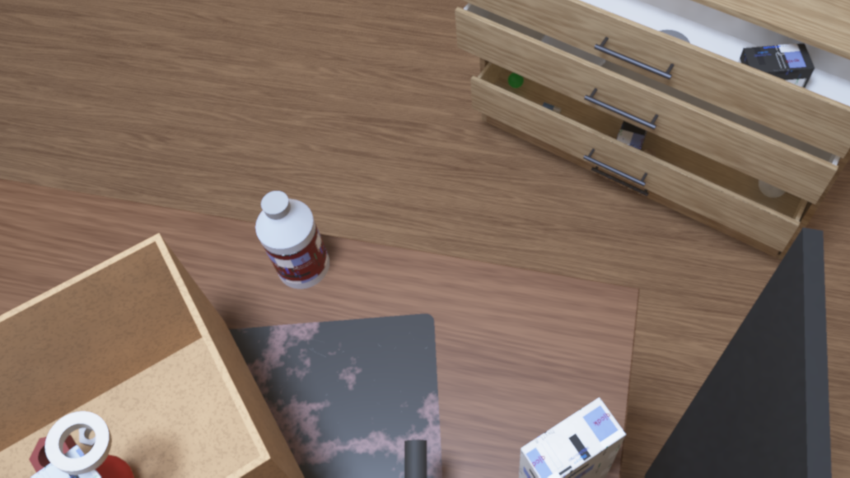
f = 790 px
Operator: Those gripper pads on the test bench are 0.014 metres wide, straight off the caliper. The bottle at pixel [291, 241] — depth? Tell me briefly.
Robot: The camera is 0.9 metres from the bottle at pixel [291, 241].
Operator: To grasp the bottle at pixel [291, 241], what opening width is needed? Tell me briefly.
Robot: 0.064 metres or so.
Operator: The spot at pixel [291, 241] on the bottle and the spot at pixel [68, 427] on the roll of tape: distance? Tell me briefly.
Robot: That's roughly 0.287 metres.
